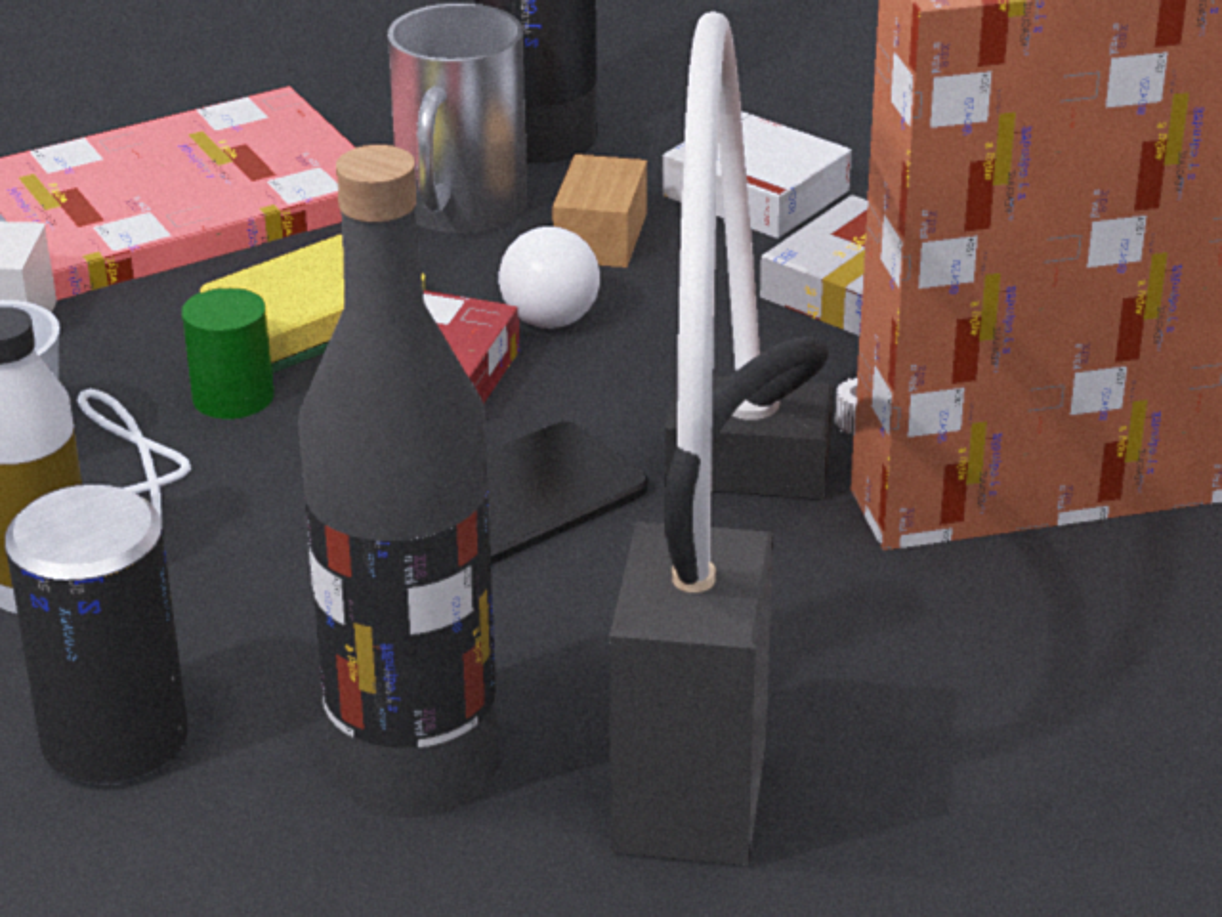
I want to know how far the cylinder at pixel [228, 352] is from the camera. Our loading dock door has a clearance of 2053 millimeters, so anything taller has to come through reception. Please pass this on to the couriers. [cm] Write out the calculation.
Real span ≈ 4.2 cm
Opposite edges: (188, 356), (268, 349)
Span in pixels = √((268 - 188)² + (356 - 349)²) = 80 px
Focal length ≈ 2540 px
Distance from the camera = focal length × real span / span in pixels = 2540 × 4.2 / 80 = 133.3 cm
